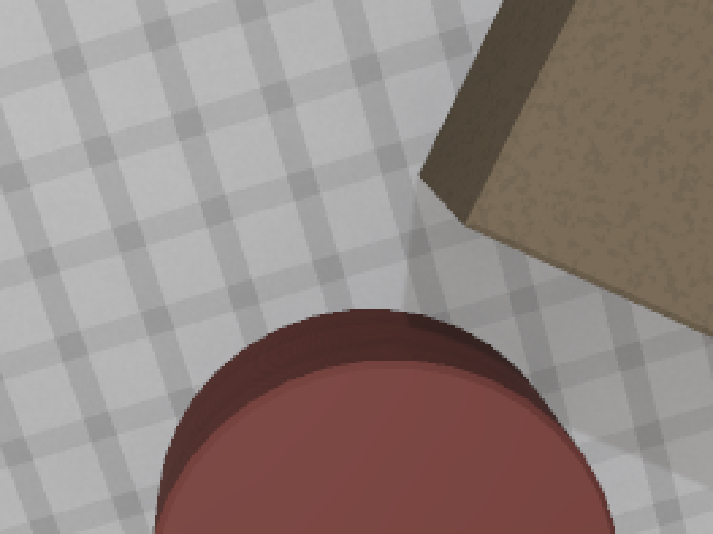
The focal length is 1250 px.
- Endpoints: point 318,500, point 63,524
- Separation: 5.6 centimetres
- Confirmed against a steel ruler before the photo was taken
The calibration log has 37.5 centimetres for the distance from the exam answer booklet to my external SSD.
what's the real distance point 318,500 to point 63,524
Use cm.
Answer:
5.6 cm
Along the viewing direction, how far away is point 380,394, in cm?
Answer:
approx. 18.9 cm
